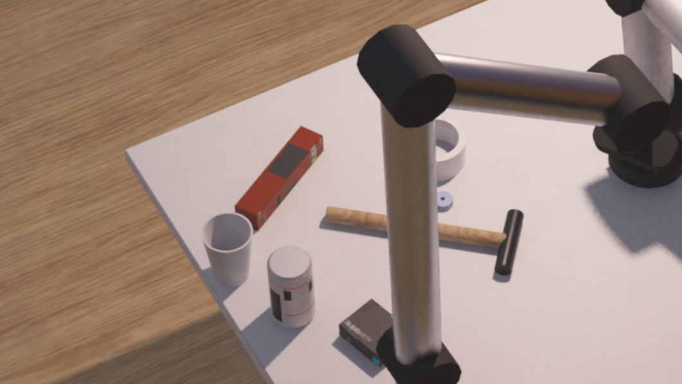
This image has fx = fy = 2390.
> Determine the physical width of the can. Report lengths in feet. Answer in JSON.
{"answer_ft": 0.2}
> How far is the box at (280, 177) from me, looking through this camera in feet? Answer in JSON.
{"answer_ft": 12.1}
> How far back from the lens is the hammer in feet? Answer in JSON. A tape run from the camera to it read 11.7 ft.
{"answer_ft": 11.7}
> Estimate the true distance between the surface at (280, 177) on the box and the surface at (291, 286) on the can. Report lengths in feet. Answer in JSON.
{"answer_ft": 0.9}
